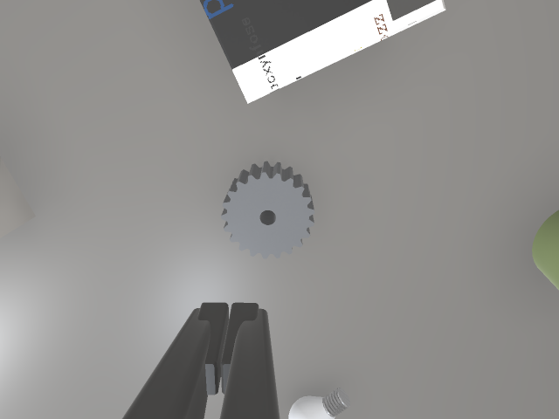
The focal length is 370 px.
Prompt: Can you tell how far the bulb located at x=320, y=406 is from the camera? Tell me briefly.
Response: In camera coordinates, the bulb located at x=320, y=406 has a depth of 21.9 cm.

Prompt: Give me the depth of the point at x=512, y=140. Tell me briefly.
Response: The distance between the lens and the point at x=512, y=140 is 17.7 cm.

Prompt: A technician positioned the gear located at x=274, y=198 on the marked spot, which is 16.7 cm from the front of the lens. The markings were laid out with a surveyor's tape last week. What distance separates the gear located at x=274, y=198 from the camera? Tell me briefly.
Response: The depth of the gear located at x=274, y=198 is 16.7 cm.

